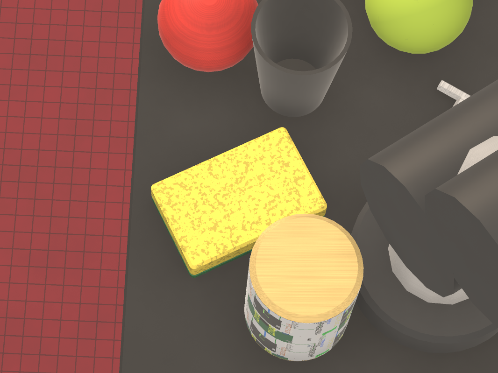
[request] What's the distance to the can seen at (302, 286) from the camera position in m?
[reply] 0.979
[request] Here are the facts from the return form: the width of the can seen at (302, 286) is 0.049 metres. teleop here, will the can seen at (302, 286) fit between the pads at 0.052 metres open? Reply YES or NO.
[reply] YES
